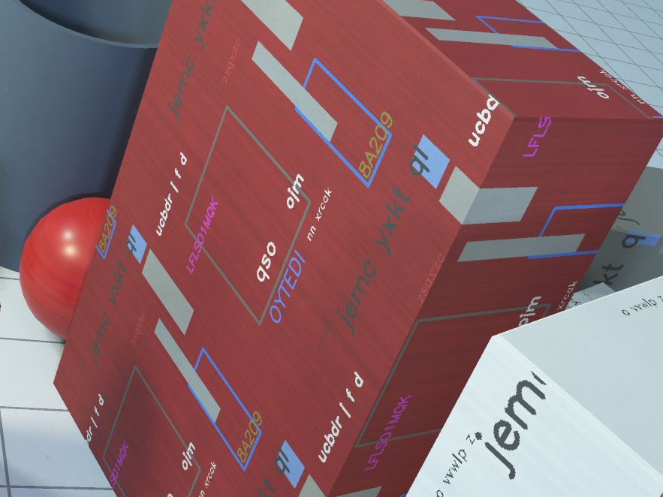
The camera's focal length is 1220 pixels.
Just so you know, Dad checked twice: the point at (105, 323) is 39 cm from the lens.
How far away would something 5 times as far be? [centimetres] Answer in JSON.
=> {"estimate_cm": 195}
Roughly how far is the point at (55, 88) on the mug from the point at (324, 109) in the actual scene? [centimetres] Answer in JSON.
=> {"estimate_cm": 16.3}
